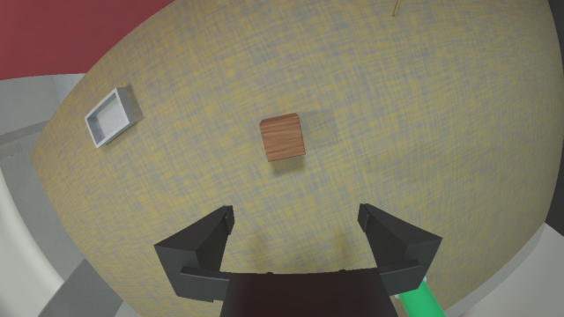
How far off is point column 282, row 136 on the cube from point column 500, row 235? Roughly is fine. They're about 76 cm apart.
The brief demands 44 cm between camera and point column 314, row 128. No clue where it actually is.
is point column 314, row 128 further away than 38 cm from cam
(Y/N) N
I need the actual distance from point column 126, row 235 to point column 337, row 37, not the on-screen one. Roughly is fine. approx 52 cm
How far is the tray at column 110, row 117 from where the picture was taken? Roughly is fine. The camera is 26 cm from the tray at column 110, row 117.
